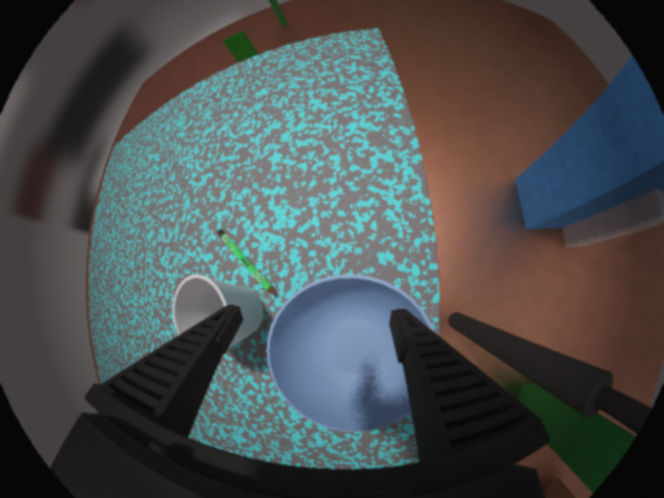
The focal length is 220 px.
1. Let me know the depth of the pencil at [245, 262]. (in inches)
10.8 in.
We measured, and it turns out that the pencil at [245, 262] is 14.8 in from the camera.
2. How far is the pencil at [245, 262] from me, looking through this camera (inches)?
14.8 in.
